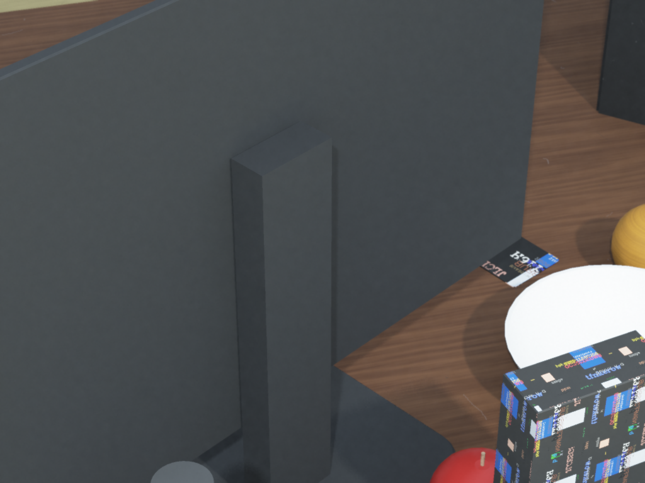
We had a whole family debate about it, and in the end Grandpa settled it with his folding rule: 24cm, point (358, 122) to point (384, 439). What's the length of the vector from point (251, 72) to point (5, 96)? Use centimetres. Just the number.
16.1
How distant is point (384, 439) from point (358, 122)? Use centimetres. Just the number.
24
